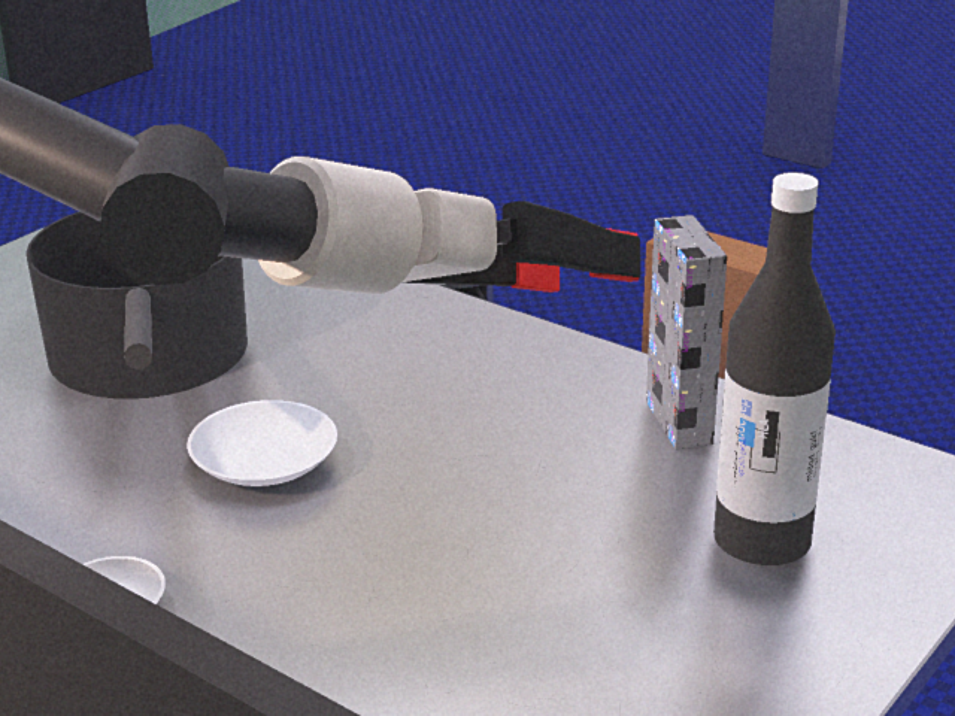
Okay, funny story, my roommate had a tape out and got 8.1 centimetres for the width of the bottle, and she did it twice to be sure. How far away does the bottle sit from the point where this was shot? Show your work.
Actual size ≈ 8.1 cm (from the question)
Opposite edges: (727, 365), (830, 373)
Size in the image = √((830 − 727)² + (373 − 365)²) = 103 px
Focal length ≈ 1560 px
Distance from the camera = focal length × actual size ÷ size in the image = 1560 × 8.1 ÷ 103 = 122.7 cm
